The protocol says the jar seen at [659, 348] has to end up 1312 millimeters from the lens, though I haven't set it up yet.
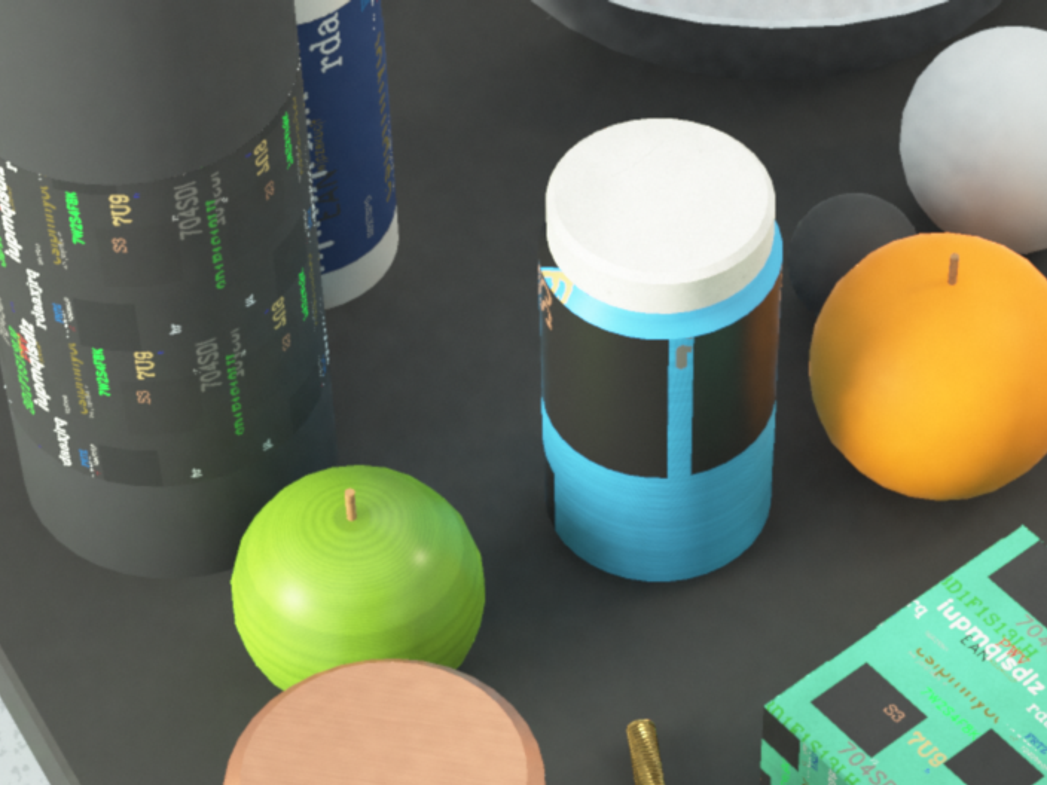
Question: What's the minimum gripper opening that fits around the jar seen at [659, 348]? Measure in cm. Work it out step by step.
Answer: Distance from the camera ≈ 97.7 cm
Edges: (542, 350), (777, 350)
Apparent span = 777 - 542 = 235 px
Focal length ≈ 3720 px
Physical span = distance from the camera × apparent span / focal length = 97.7 × 235 / 3720 = 6.2 cm
